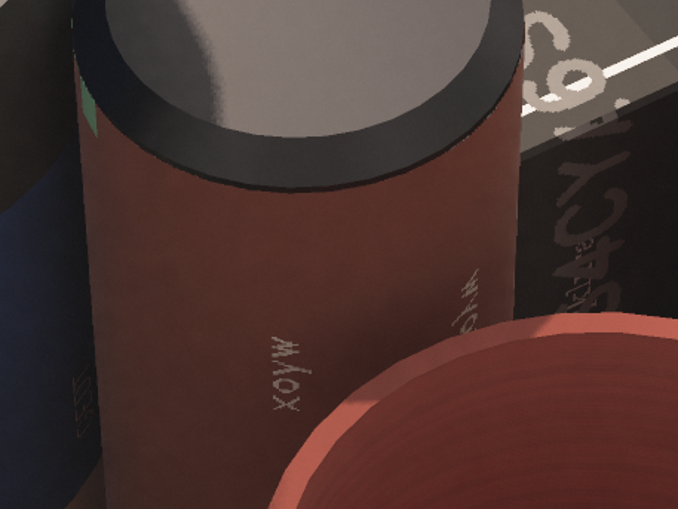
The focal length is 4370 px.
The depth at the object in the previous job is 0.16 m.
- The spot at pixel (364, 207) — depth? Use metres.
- 0.5 m.
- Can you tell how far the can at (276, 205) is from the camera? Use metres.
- 0.498 m.
